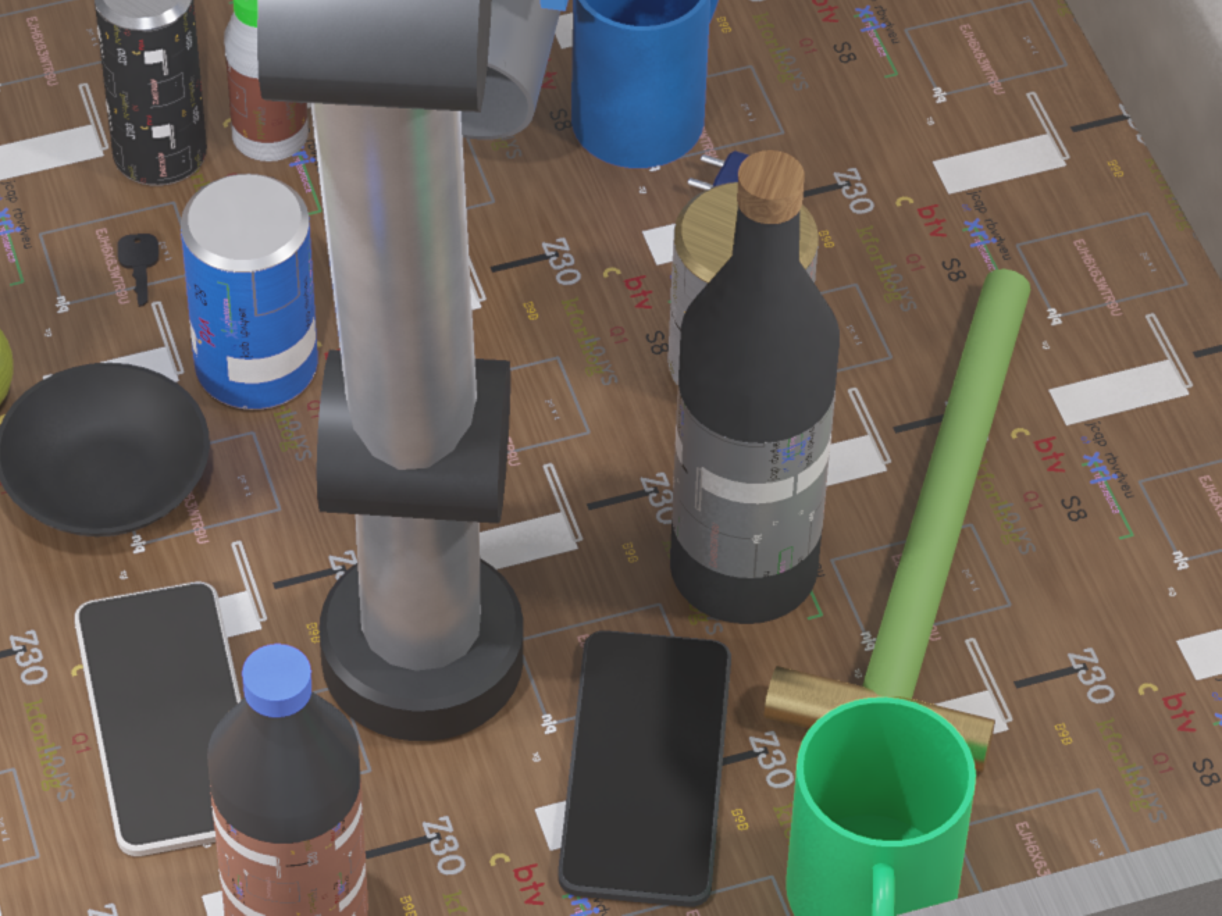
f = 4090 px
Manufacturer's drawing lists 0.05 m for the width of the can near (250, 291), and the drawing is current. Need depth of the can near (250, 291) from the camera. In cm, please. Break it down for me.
Actual size = 5.0 cm (your figure)
Edge pixels: (187, 295), (311, 288)
Size in the image = √((311 - 187)² + (295 - 288)²) = 124 px
Distance = focal length · actual size / size in the image = 4090 · 5.0 / 124 = 164.9 cm
